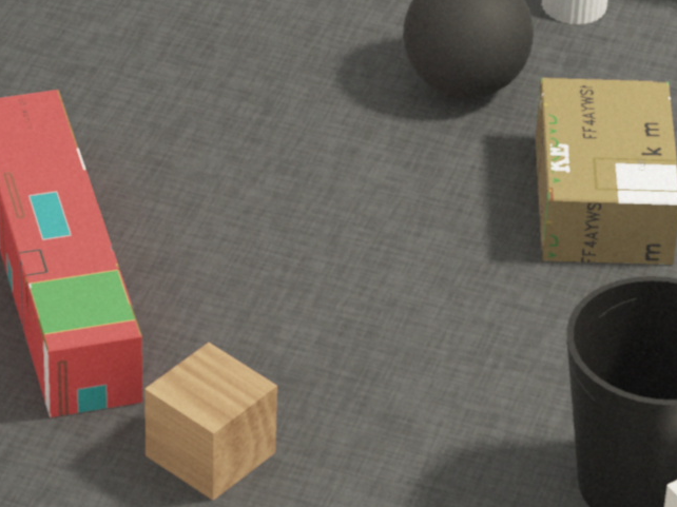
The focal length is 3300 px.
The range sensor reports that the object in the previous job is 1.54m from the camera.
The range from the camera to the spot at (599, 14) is 1.76m.
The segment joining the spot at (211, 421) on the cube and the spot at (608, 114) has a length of 0.3m.
